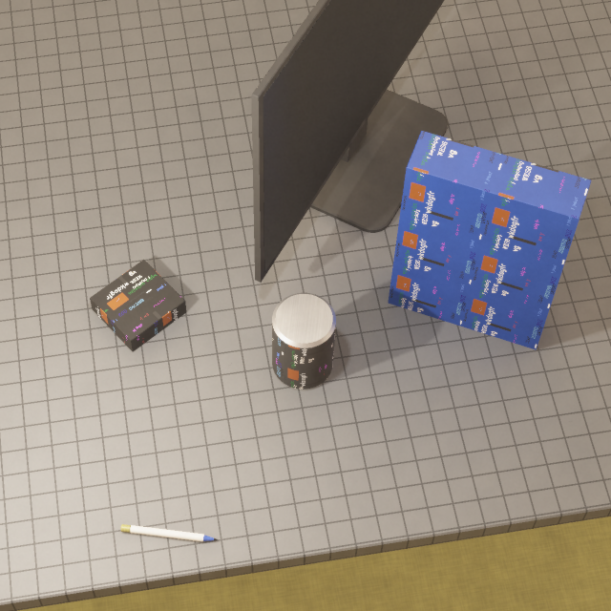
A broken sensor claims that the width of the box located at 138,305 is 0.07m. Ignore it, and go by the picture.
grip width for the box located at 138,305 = 0.09m
